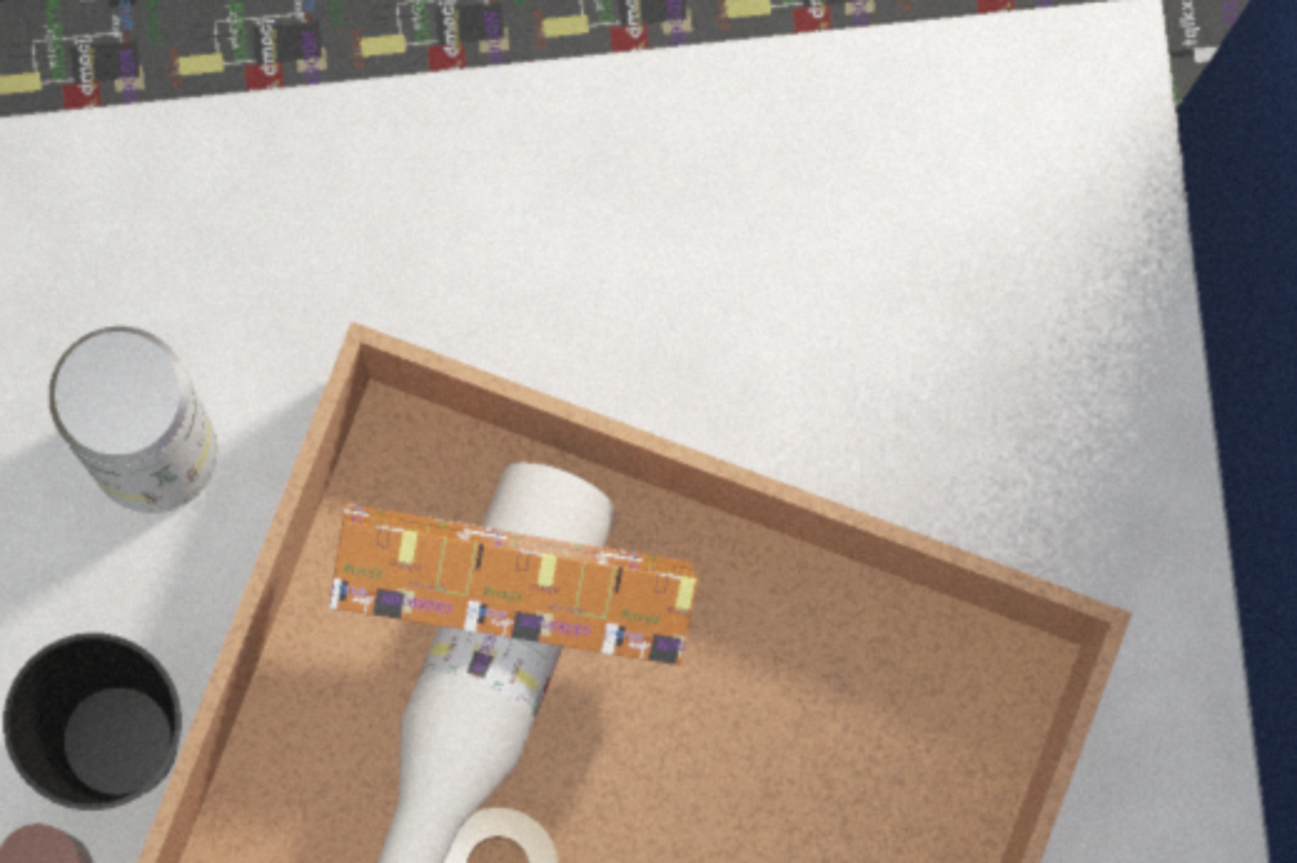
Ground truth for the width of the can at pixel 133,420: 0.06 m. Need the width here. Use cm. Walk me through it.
True size: about 6.0 cm (from the question)
Answer: 6.0 cm
